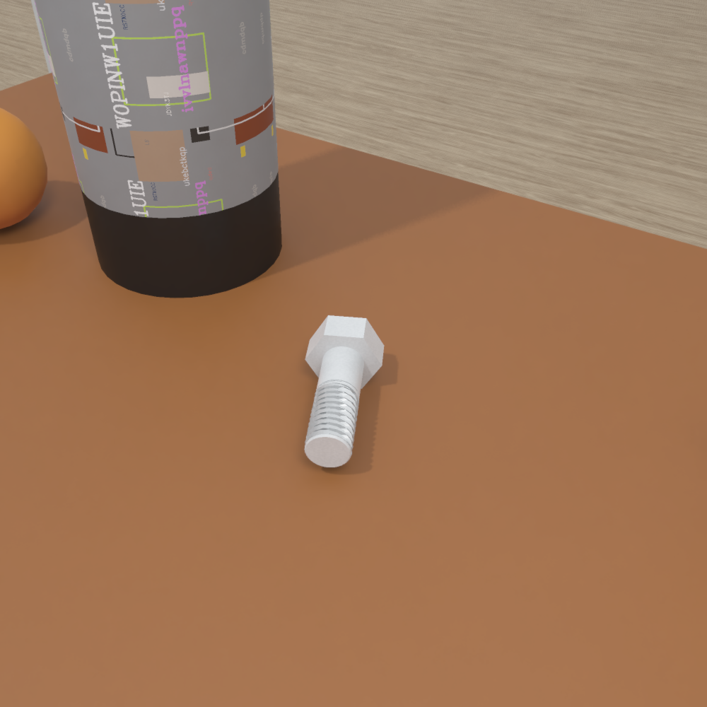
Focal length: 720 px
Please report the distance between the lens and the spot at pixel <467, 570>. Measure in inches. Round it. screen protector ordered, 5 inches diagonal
9 inches

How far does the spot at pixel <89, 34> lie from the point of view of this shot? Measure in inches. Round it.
10 inches

